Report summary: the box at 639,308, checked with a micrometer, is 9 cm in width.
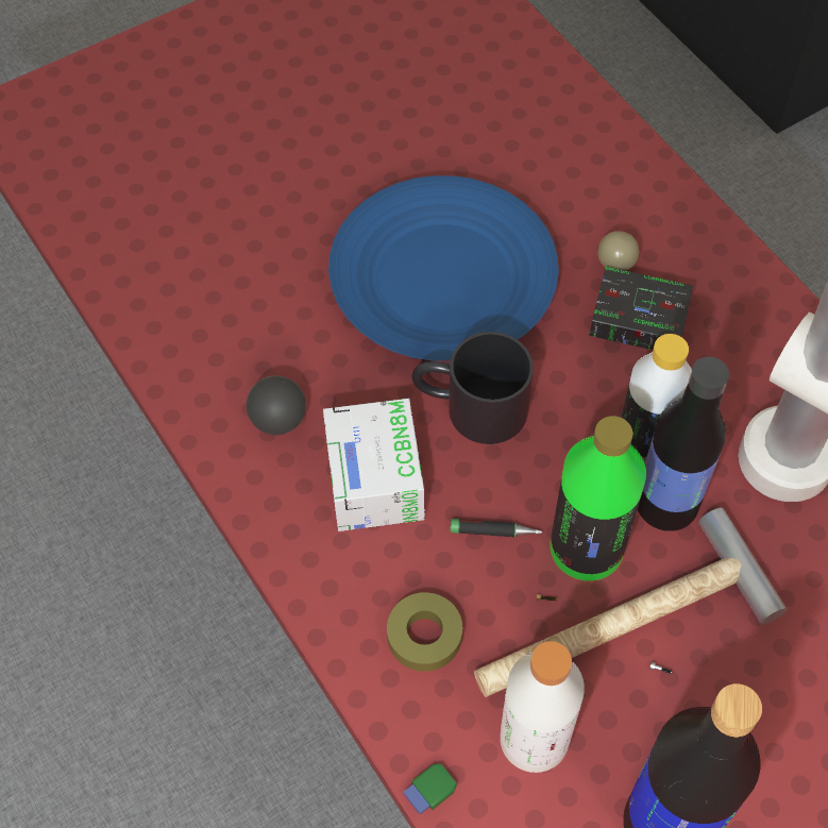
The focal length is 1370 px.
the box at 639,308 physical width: 9 cm
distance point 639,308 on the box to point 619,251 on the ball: 7 cm
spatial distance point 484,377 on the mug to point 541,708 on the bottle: 42 cm
